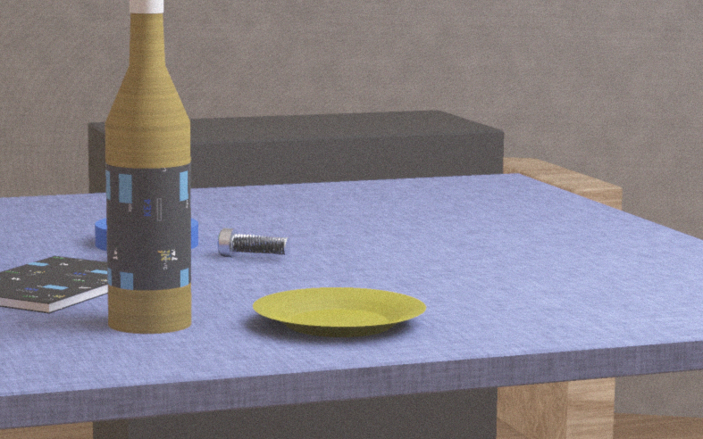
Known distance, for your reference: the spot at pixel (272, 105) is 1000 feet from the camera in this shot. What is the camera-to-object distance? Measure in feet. That 1000 feet doesn't fit this picture. I'd estimate 15.7 feet.
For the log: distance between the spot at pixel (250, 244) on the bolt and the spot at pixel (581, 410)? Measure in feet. 8.1 feet
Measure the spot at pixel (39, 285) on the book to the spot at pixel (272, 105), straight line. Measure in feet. 9.8 feet
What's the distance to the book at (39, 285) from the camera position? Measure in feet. 5.9 feet
